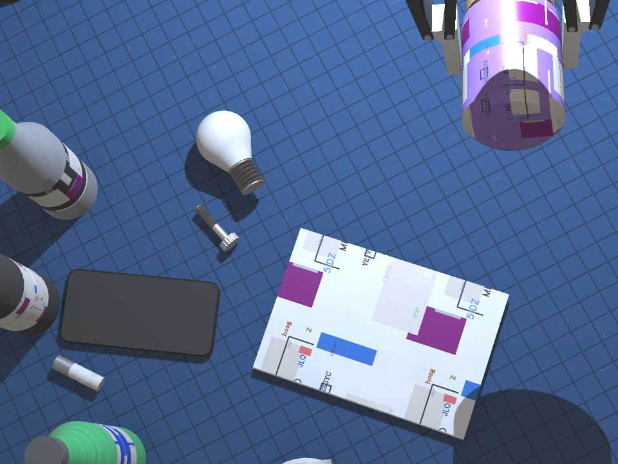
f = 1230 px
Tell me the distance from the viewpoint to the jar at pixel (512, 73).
about 83 centimeters
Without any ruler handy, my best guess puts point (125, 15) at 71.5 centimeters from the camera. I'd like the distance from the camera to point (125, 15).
about 123.9 centimeters
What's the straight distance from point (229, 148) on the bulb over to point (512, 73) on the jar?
about 39 centimeters
